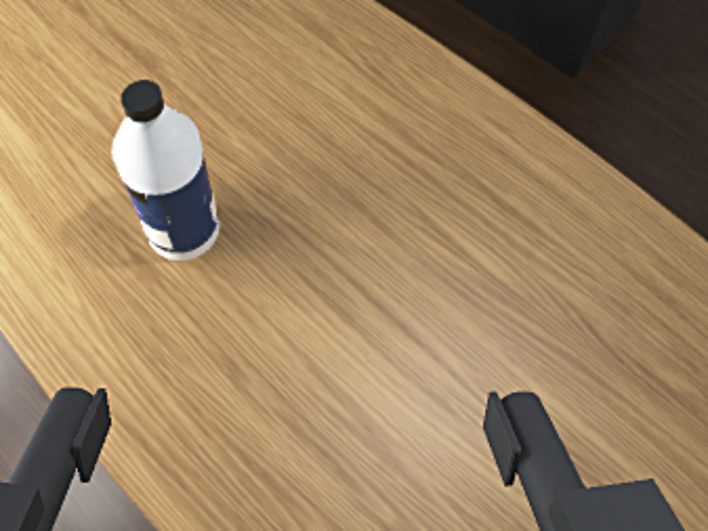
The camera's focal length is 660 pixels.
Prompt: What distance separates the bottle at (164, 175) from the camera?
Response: 47.6 cm

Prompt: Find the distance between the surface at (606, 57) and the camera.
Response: 157.7 cm

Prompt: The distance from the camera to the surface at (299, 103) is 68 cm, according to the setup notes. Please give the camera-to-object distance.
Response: 68 cm

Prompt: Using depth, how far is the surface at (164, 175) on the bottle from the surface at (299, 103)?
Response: 24.6 cm

